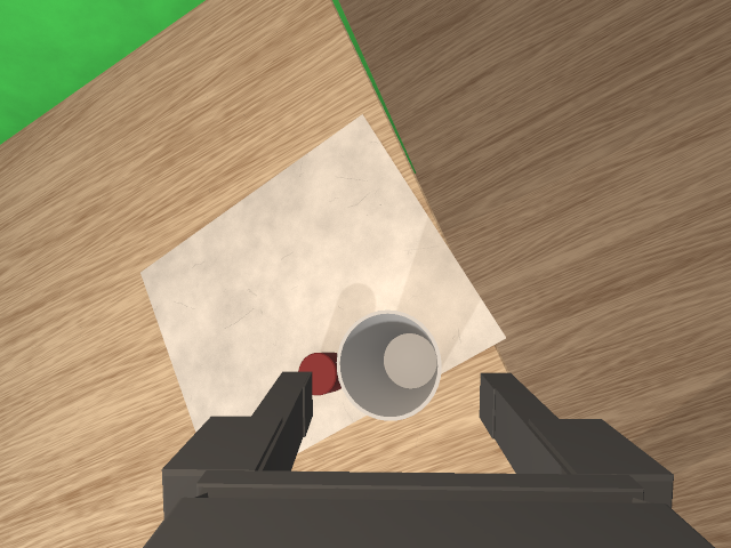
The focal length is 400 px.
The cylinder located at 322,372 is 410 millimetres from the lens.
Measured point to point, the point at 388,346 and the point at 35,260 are 593 millimetres apart.
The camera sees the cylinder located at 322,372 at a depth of 410 millimetres.
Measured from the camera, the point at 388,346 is 431 millimetres away.
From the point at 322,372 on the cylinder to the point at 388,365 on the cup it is 71 millimetres.
